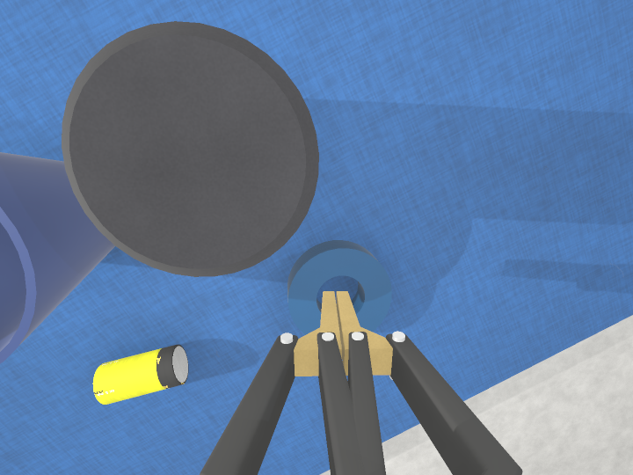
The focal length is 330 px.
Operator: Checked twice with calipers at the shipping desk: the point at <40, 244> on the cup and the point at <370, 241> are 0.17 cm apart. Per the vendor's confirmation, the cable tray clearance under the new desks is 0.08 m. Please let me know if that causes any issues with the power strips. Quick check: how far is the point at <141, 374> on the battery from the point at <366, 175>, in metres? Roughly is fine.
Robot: About 0.19 m
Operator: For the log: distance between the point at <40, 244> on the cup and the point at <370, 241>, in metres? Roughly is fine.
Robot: That 0.17 cm doesn't fit this picture. I'd estimate 0.17 m.
